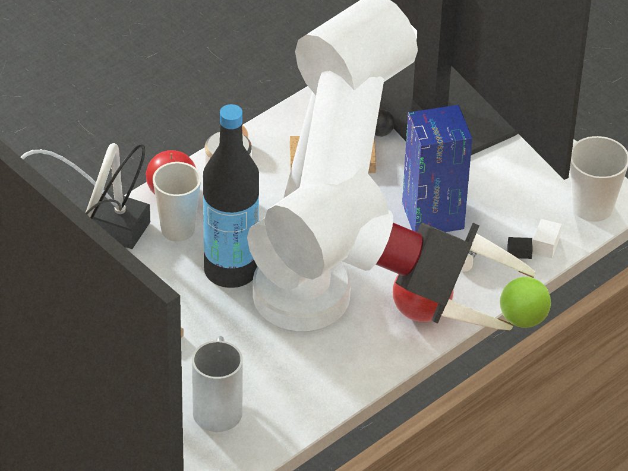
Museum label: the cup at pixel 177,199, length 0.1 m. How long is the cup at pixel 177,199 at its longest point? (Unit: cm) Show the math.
Physical size: about 10.0 cm (given)
Answer: 10.0 cm
